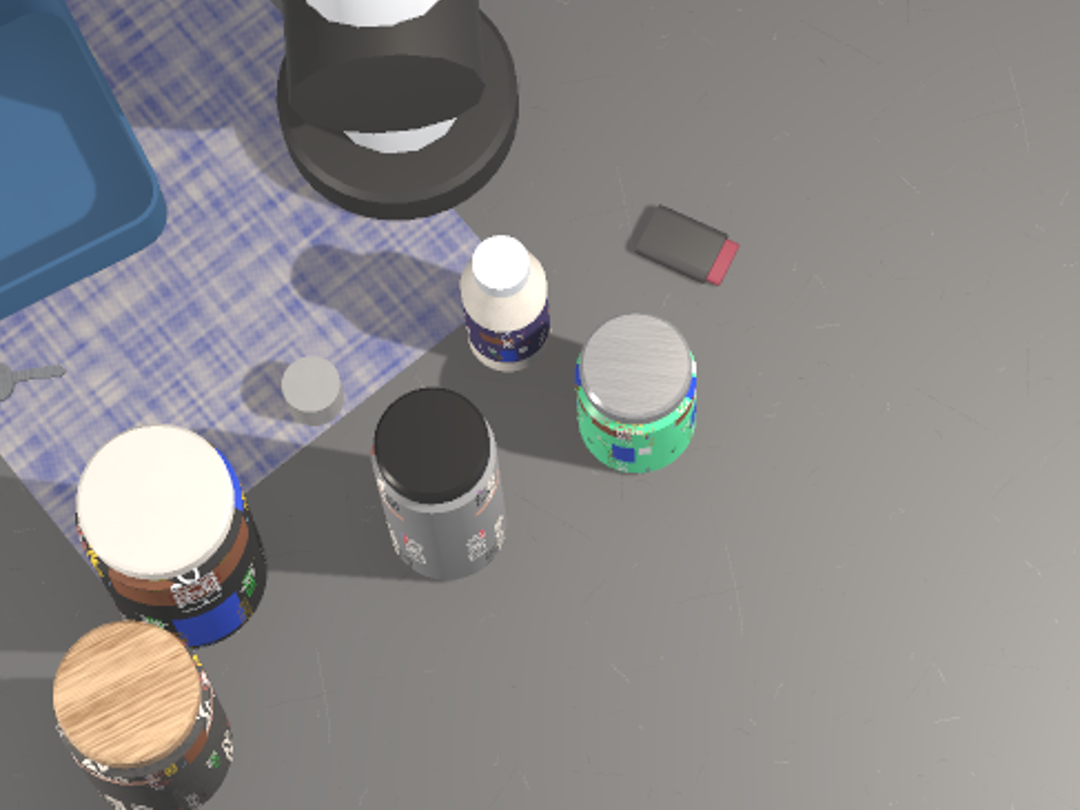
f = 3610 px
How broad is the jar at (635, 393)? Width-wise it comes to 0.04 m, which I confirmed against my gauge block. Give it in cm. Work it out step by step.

Real size = 4.0 cm (as stated)
No estimate is needed, so the answer is 4.0 cm.
